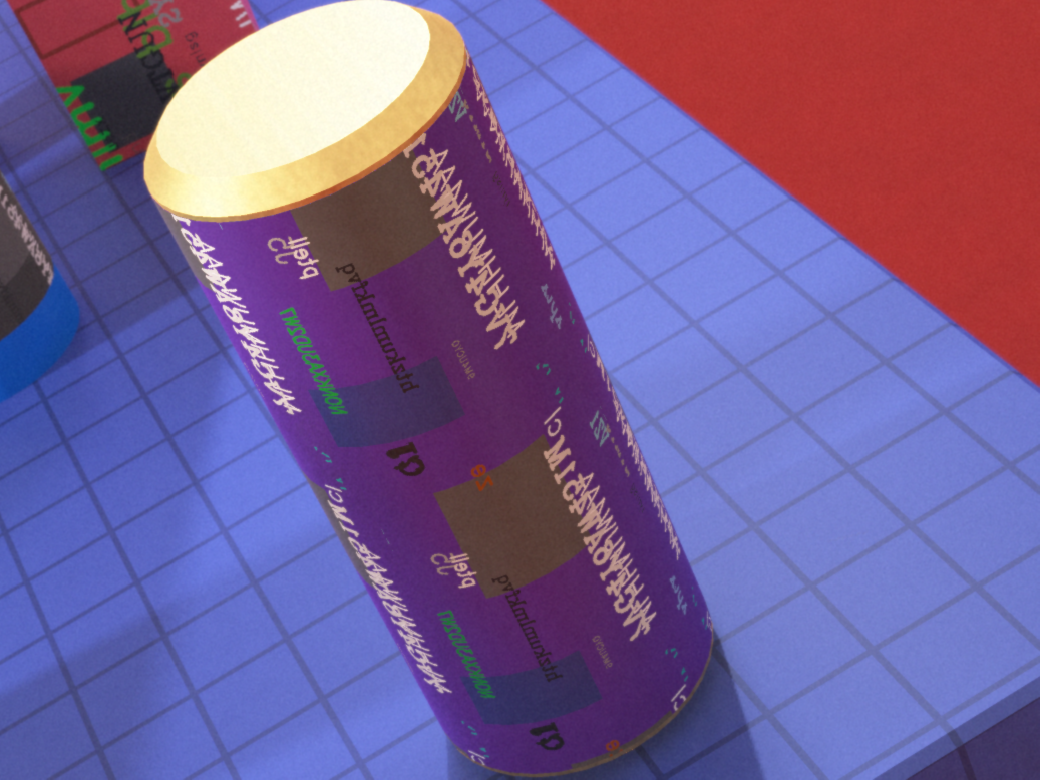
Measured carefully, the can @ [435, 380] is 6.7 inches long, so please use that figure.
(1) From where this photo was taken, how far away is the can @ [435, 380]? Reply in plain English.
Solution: The camera is separated from the can @ [435, 380] by 17.3 inches.
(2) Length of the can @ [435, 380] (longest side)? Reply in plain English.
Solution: The true length of the can @ [435, 380], not its pixel size, is 6.7 inches.
